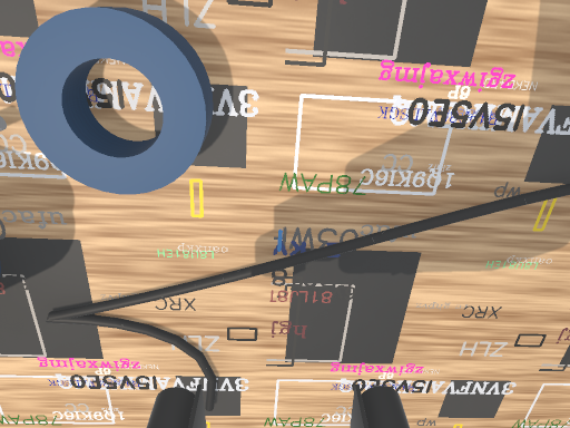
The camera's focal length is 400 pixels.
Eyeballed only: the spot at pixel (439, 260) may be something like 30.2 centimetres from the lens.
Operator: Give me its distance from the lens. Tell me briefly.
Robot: The spot at pixel (439, 260) sits about 18.6 centimetres away.
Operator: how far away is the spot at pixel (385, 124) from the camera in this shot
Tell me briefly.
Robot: About 15.5 centimetres from the camera.
